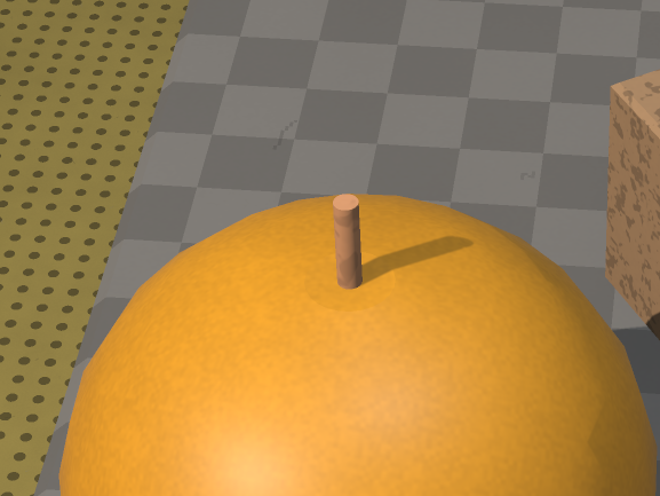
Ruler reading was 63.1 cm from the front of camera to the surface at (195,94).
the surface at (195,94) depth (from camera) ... 63.1 cm
